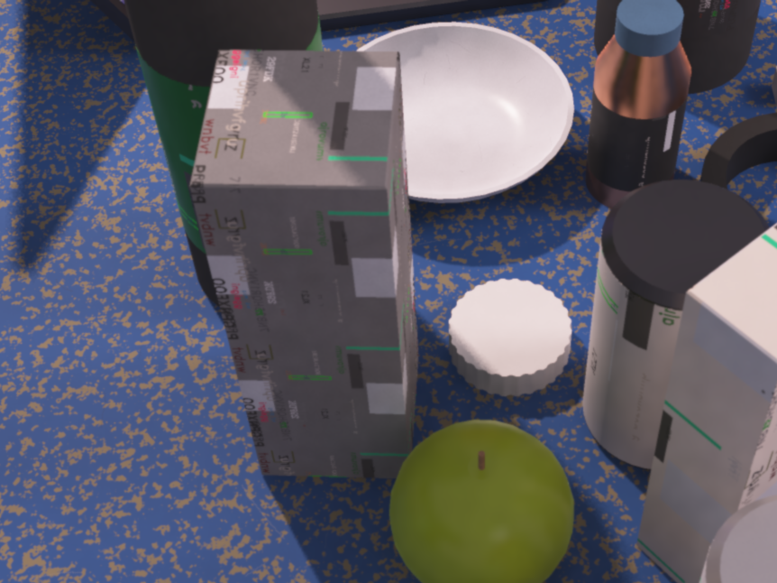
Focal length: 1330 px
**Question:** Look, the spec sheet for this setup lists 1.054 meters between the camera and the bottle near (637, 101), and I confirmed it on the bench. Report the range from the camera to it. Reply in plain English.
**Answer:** Along the camera's viewing axis, the bottle near (637, 101) is 1.054 meters out.

